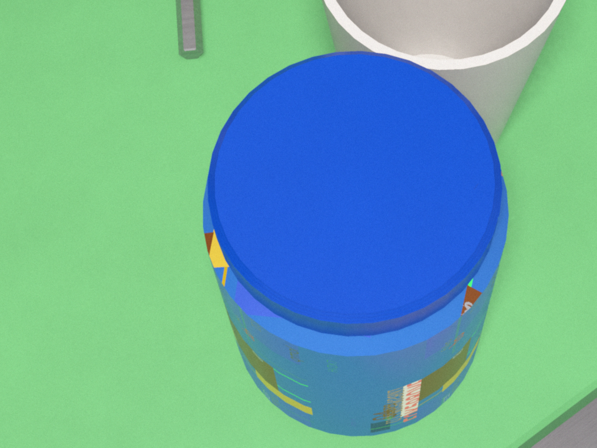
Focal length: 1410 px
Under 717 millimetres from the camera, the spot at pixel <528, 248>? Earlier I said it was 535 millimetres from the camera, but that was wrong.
Yes.
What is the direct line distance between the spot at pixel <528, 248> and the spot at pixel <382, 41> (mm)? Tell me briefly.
It comes to 86 millimetres.
